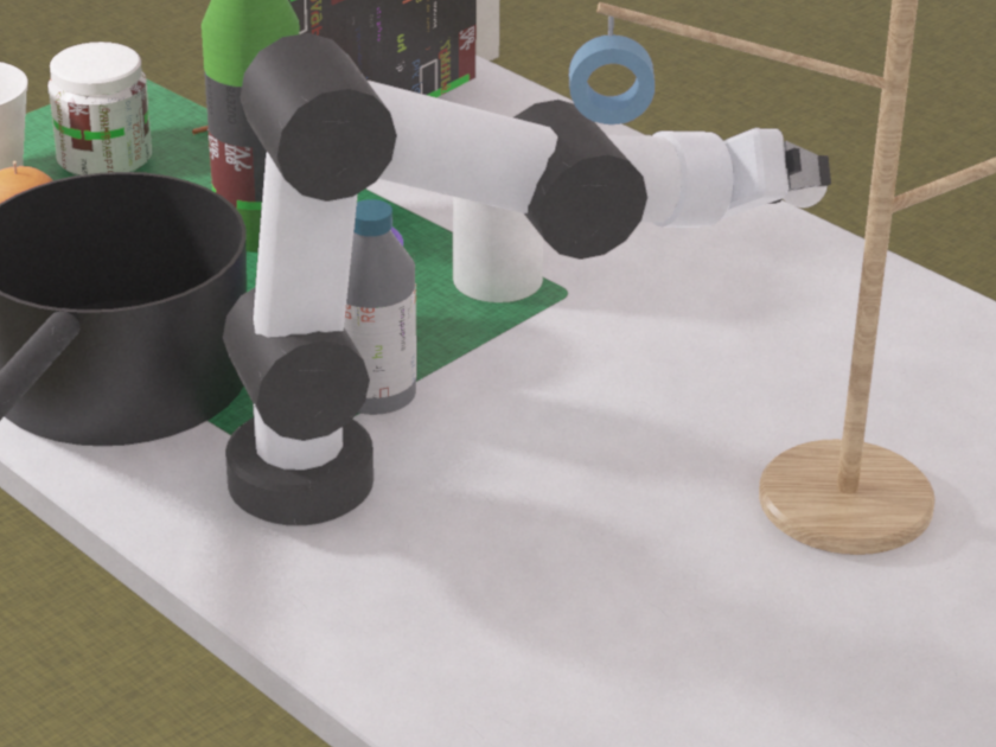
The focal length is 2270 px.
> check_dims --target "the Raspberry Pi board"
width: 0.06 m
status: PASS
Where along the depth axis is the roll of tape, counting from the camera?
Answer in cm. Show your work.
True size ~ 5.1 cm
Opposite edges: (569, 80), (653, 80)
Size in pixels = 653 - 569 = 84 px
Depth = focal length * true size / size in pixels = 2270 * 5.1 / 84 = 137.8 cm
